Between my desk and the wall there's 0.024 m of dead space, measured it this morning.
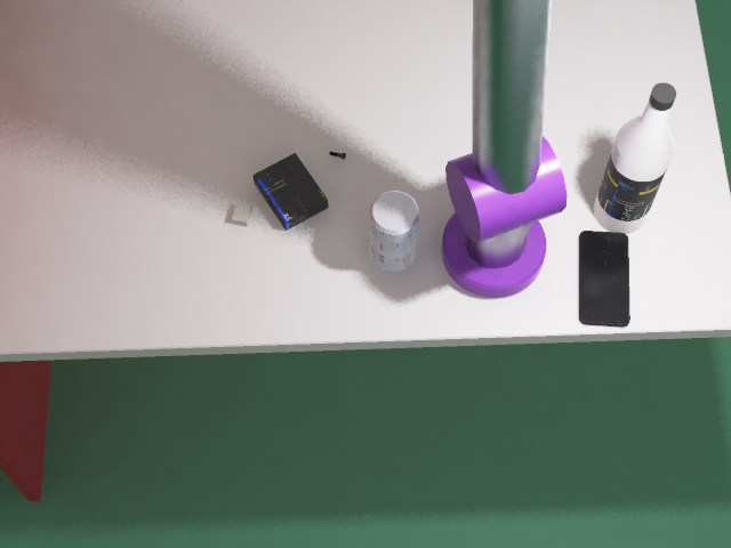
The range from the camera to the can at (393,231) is 1.68 m.
